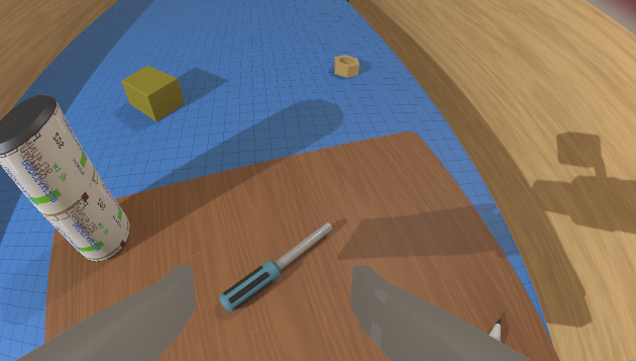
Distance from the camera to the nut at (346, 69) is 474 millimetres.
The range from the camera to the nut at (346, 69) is 474 millimetres.
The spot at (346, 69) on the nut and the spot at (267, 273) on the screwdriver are 358 millimetres apart.
